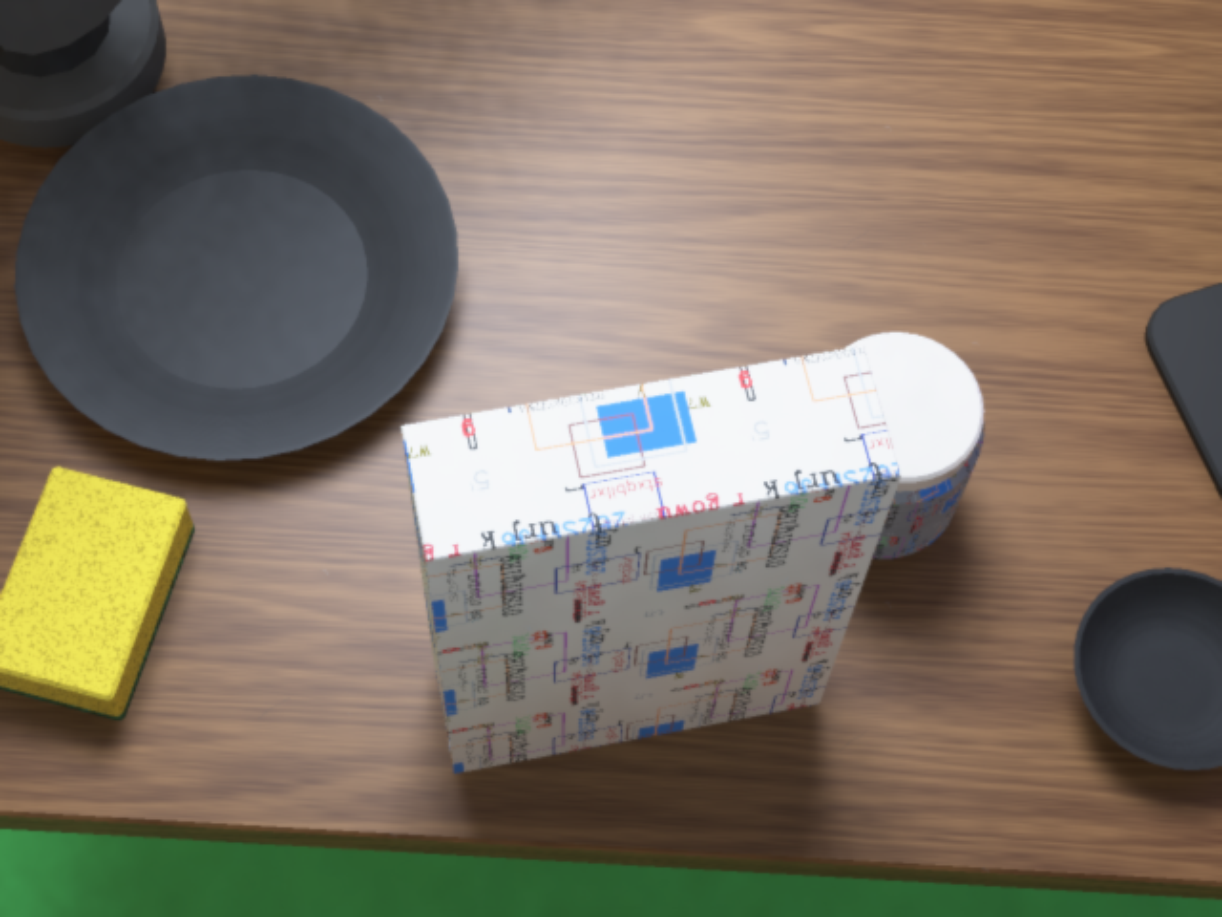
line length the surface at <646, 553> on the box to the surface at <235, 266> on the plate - 42.2 centimeters
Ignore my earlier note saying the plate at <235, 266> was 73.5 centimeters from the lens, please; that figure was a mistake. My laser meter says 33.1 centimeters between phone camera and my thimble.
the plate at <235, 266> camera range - 120.7 centimeters
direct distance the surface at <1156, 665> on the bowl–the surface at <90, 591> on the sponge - 54 centimeters
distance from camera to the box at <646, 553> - 87.7 centimeters
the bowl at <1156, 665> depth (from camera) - 112.5 centimeters
